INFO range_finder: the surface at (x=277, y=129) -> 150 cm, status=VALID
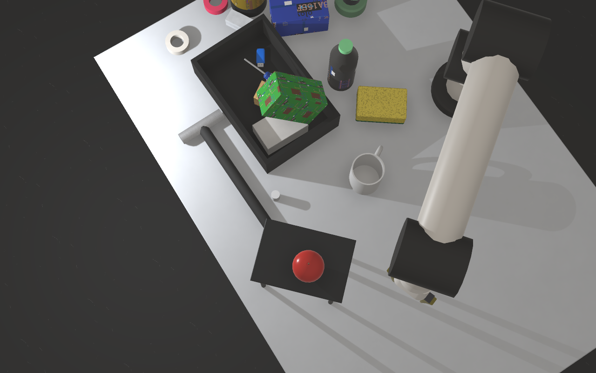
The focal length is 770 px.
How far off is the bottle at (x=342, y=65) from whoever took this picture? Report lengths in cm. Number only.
145
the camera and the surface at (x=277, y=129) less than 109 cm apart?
no
